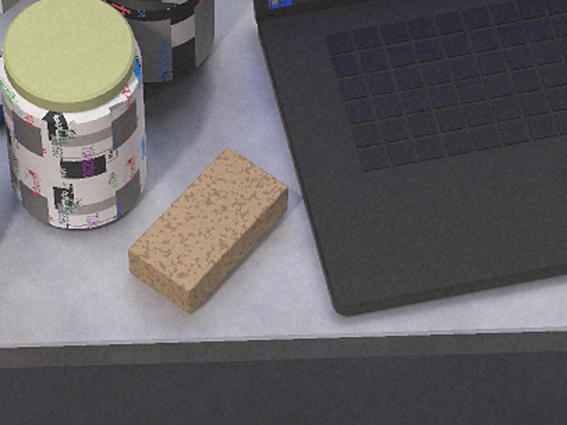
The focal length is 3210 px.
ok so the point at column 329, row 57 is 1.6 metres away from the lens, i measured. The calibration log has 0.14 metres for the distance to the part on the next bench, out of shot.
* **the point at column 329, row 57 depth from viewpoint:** 1.6 metres
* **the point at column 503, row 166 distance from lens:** 1.6 metres
